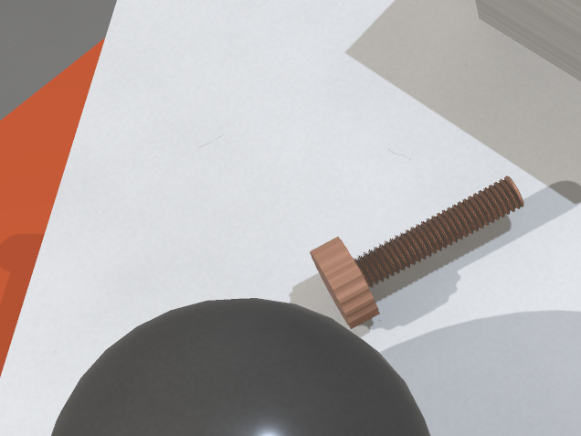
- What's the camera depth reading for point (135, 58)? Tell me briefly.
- The camera depth at point (135, 58) is 345 millimetres.
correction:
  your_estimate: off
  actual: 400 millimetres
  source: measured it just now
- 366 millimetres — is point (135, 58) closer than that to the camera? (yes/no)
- No
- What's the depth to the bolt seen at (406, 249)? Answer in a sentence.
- Along the camera's viewing axis, the bolt seen at (406, 249) is 352 millimetres out.
